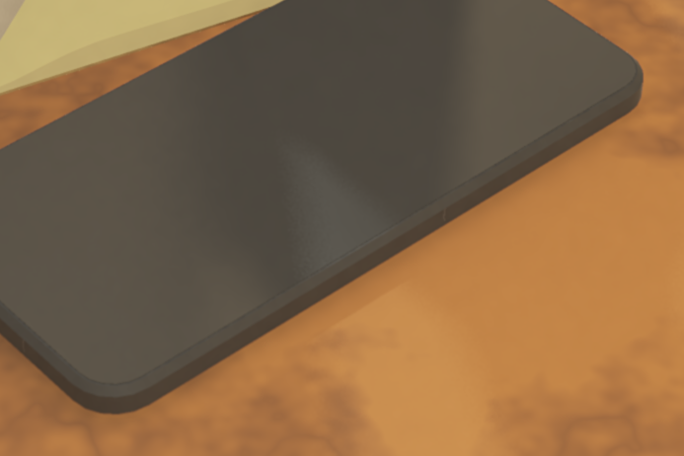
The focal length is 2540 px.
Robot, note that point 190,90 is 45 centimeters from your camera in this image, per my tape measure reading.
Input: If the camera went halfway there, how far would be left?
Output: 22.5 centimeters.
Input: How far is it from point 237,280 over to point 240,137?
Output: 3.6 centimeters.
